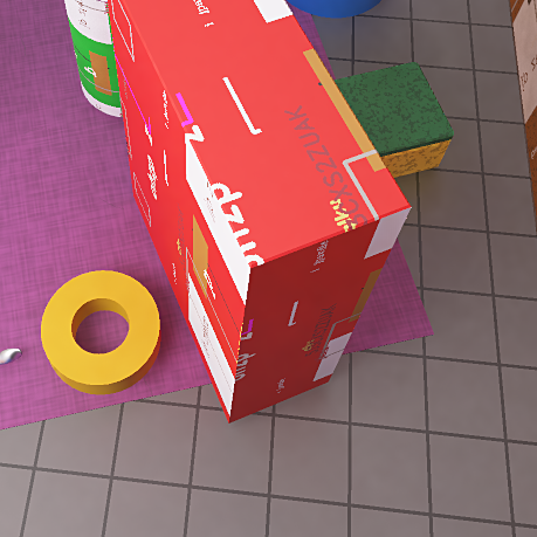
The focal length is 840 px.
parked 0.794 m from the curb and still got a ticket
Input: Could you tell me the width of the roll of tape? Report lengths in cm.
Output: Around 6.4 cm
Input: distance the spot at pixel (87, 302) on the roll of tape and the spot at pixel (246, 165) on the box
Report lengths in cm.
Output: Around 20.7 cm
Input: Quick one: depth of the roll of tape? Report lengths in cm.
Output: Around 46.7 cm
